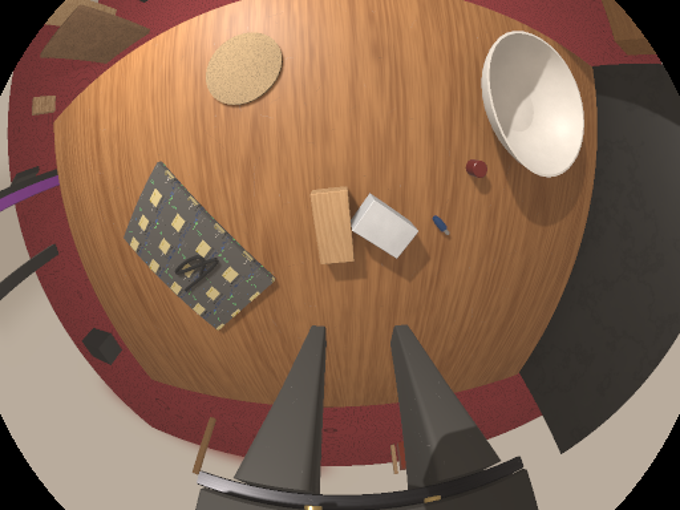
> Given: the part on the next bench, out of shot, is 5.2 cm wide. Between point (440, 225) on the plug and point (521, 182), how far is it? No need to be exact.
15 cm
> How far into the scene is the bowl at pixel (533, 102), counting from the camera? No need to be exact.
19 cm
